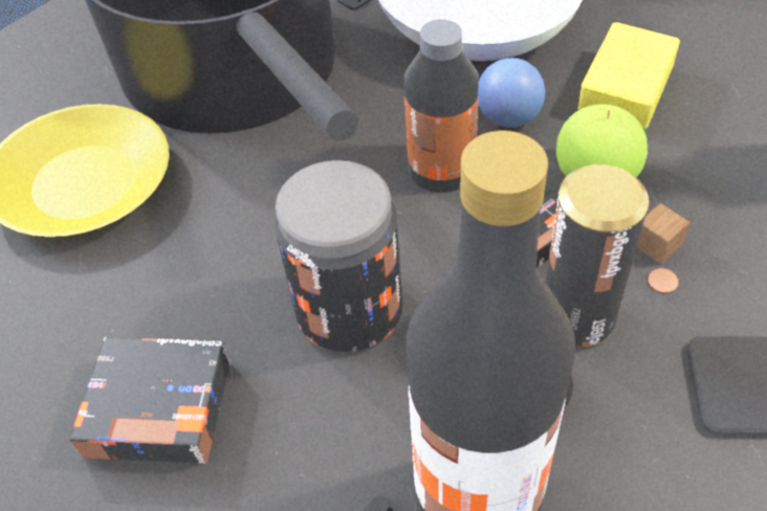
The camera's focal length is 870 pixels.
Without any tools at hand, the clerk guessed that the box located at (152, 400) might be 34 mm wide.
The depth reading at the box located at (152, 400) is 549 mm.
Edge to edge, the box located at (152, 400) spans 84 mm.
